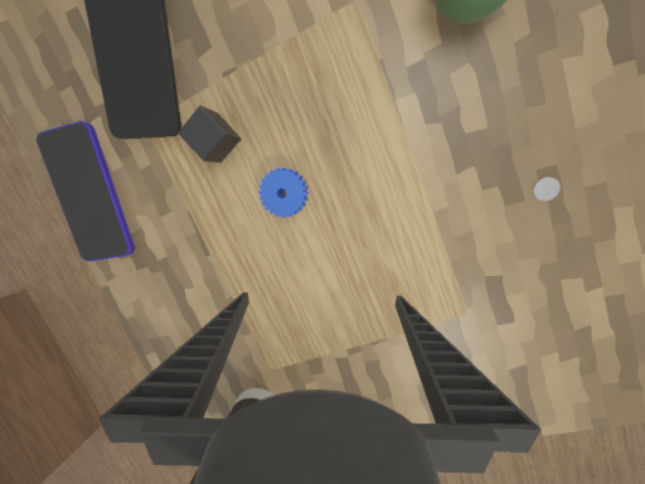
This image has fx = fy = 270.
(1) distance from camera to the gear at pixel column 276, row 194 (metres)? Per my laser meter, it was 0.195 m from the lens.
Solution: Depth: 0.195 m.
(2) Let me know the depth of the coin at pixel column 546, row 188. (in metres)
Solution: The camera is 0.178 m from the coin at pixel column 546, row 188.
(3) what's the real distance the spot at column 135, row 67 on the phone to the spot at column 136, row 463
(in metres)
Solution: Straight line: 1.65 m.
